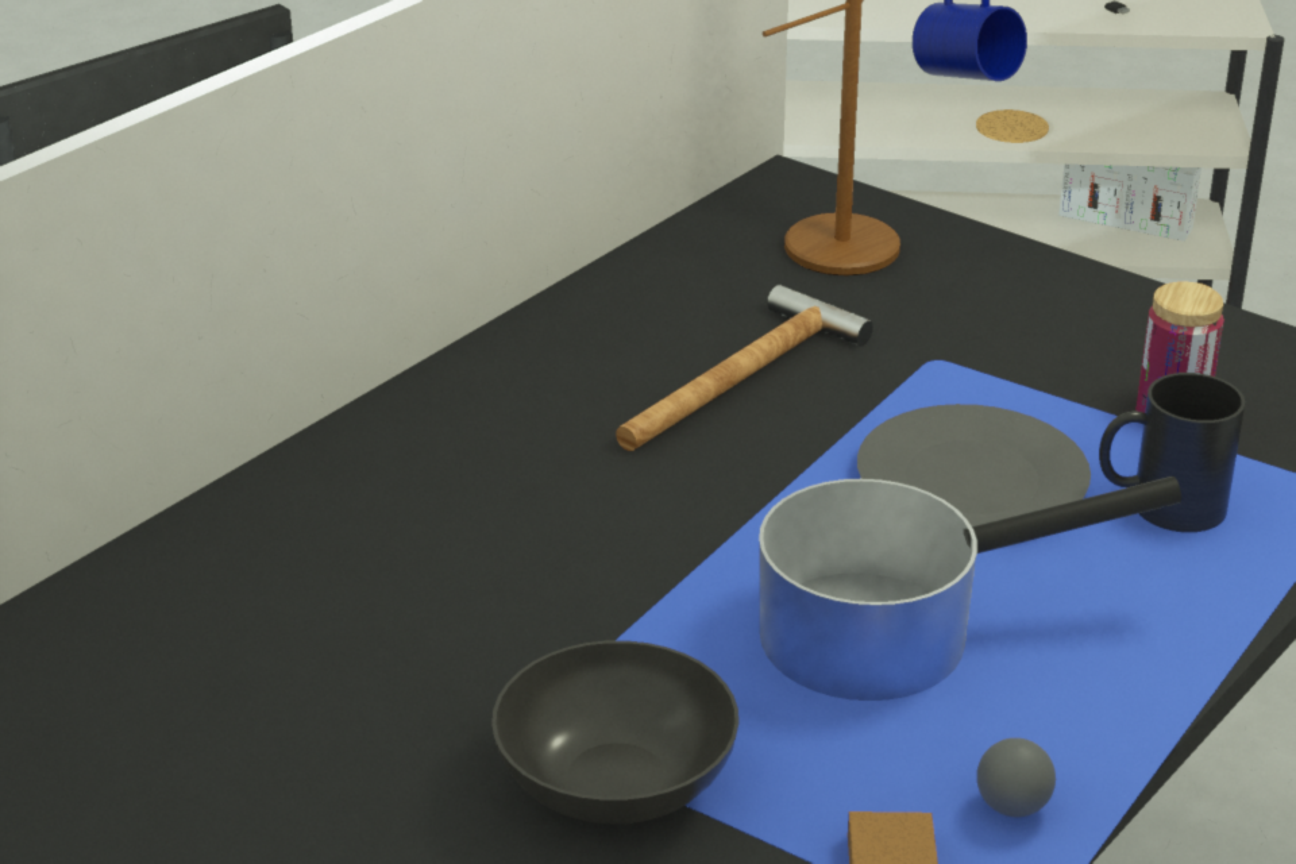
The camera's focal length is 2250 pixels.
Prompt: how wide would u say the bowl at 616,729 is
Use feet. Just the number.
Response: 0.6

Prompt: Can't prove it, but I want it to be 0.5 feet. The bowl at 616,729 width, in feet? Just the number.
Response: 0.6

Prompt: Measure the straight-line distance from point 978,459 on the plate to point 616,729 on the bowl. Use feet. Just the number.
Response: 1.6

